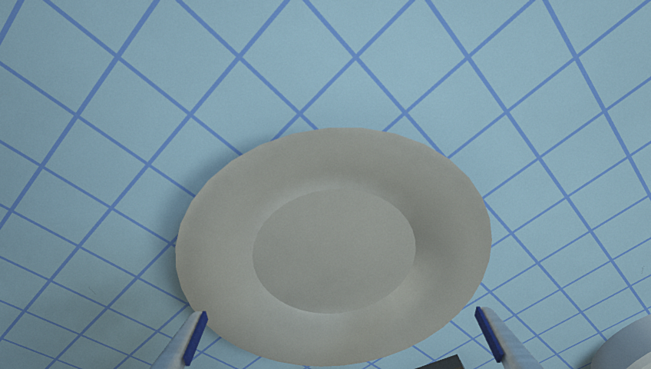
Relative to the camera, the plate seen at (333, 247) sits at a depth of 15.6 cm.
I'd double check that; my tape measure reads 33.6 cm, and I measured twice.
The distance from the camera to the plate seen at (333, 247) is 33.6 cm.
